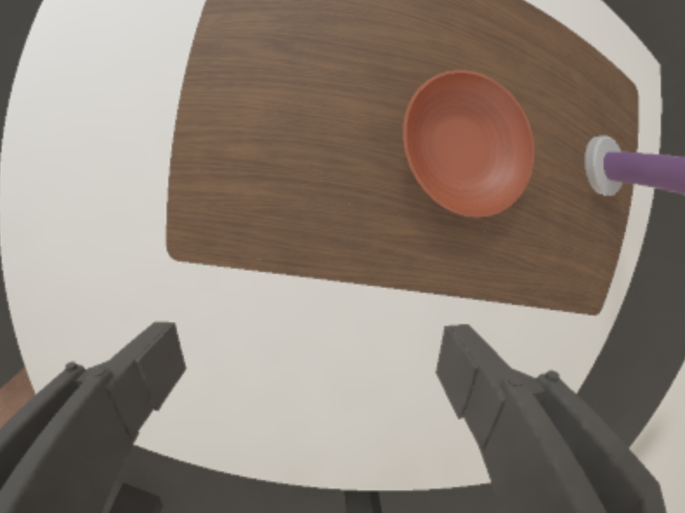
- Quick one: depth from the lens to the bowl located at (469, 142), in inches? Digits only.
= 11.7
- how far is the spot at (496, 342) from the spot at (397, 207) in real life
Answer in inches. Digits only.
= 9.6
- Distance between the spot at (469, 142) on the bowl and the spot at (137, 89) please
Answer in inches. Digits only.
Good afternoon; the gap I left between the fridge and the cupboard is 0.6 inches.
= 15.4
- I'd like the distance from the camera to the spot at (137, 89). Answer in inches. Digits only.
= 10
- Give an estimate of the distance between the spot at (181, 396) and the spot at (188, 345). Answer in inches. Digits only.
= 3.9
